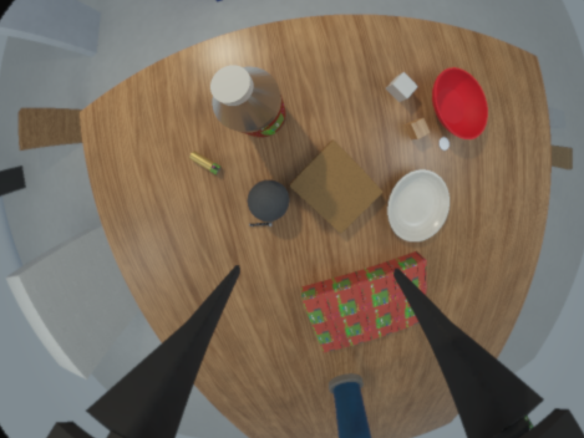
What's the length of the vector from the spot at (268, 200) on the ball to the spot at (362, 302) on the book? 9 inches
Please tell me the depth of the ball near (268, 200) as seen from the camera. 11 inches
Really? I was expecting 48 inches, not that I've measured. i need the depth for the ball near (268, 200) 11 inches
